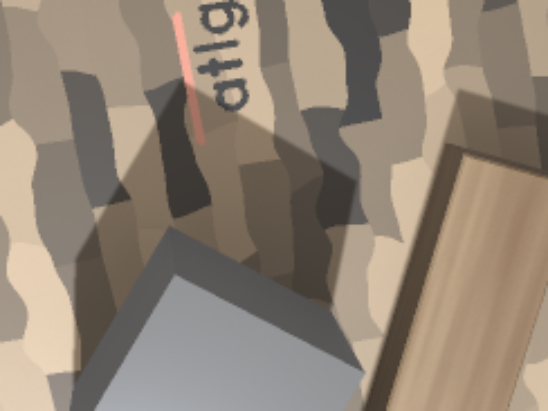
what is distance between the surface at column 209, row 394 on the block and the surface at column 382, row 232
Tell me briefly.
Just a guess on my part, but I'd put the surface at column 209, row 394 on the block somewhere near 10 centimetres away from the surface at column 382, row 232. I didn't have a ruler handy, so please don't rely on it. 6 centimetres or so.
